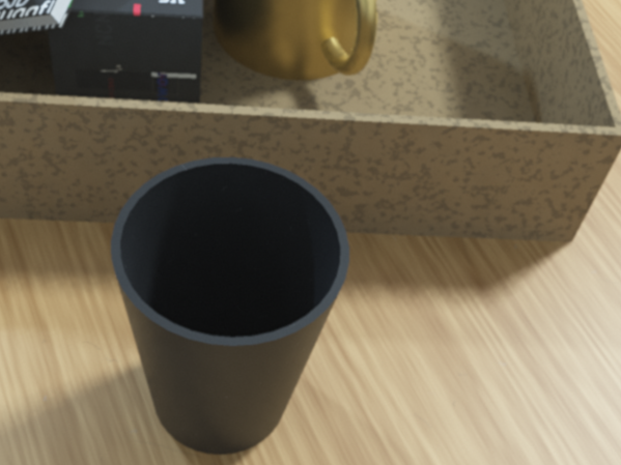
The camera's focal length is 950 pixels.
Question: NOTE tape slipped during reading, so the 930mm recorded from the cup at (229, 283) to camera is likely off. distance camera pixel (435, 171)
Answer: Somewhere near 421mm.

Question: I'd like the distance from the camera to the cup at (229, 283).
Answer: 380mm, roughly.

